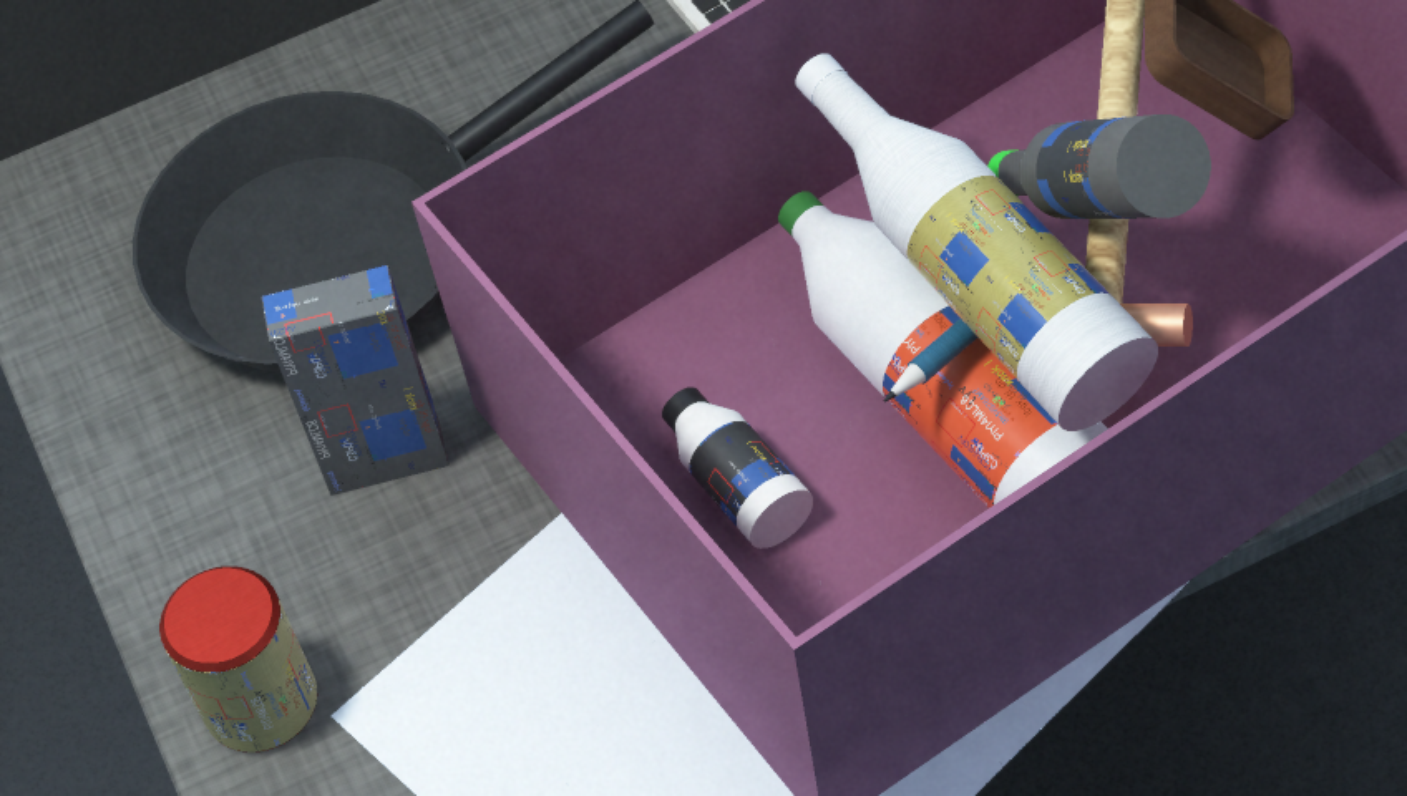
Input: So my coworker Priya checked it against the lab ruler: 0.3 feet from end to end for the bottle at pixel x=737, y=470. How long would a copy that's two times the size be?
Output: That comes to 0.6 feet.
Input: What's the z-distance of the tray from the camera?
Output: The camera is 4.5 feet from the tray.
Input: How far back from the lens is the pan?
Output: Depth: 5.1 feet.
